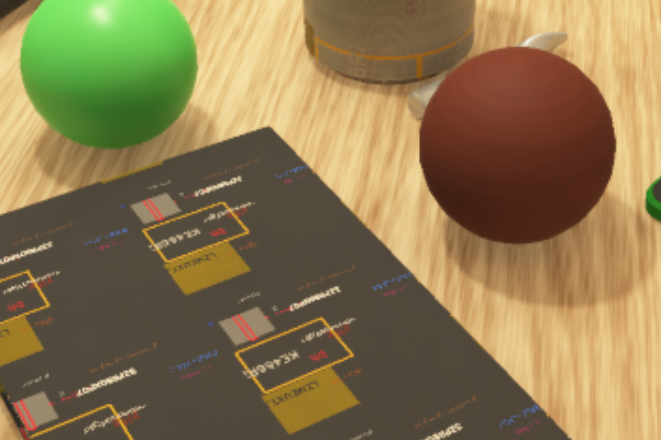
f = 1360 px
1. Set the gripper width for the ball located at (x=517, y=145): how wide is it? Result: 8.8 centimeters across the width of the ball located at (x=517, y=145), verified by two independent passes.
It's 8.8 centimeters.
